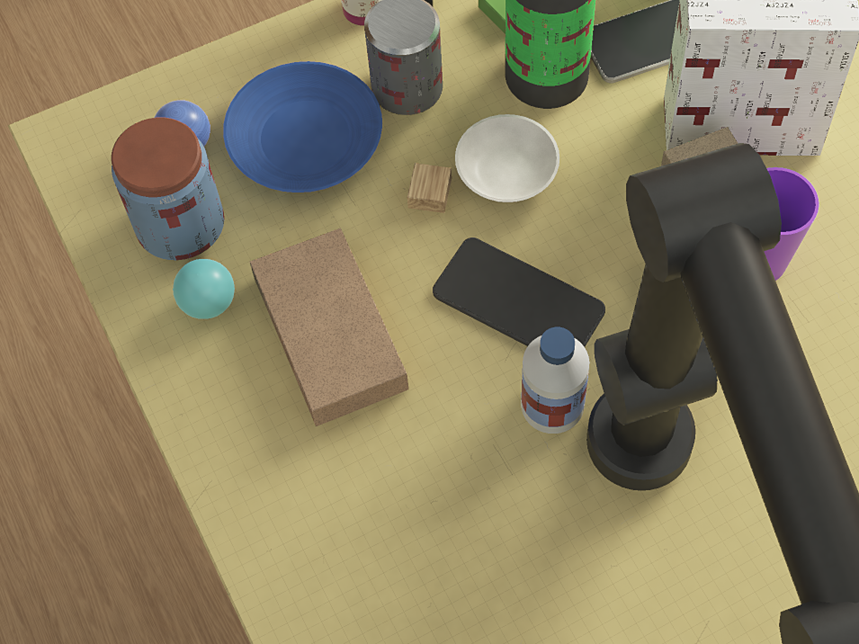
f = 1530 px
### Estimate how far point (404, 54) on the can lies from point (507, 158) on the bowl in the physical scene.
Approximately 0.15 meters.

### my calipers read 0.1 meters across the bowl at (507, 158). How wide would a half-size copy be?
That comes to 0.05 meters.

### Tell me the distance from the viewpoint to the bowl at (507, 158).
The depth is 1.49 meters.

